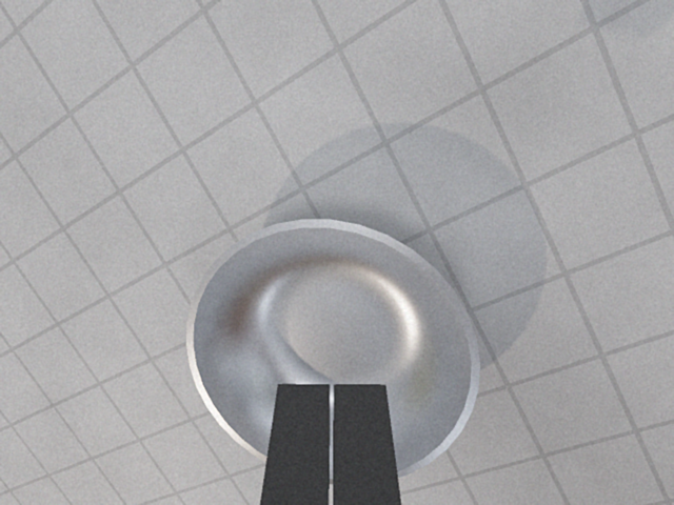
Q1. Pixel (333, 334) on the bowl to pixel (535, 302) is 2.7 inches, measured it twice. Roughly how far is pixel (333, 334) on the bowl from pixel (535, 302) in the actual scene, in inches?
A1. 2.7 inches.

